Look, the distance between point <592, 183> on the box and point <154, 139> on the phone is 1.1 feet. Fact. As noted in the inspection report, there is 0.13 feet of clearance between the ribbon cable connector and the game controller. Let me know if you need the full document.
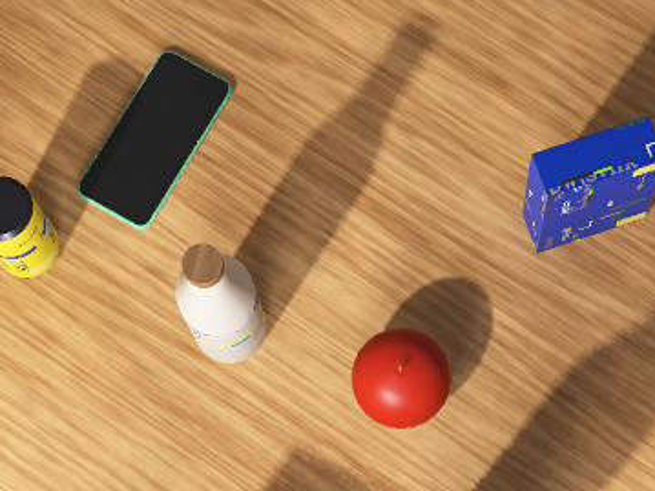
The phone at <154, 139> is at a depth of 4.9 feet.
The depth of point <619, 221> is 4.8 feet.
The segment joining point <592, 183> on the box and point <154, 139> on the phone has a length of 1.1 feet.
